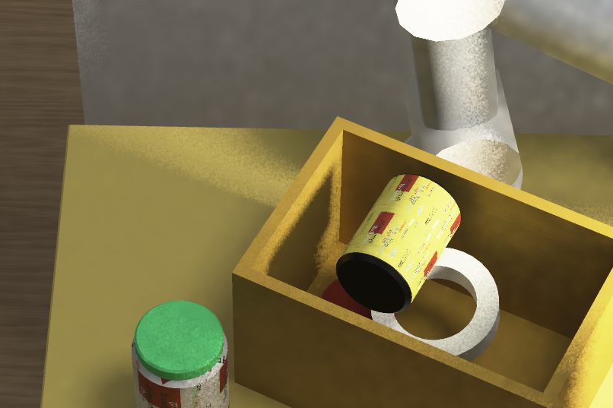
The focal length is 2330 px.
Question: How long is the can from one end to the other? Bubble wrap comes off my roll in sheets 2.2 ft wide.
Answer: 0.4 ft

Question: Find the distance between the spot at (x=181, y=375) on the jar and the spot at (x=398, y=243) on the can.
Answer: 0.7 ft

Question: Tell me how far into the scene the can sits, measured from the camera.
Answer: 6.6 ft

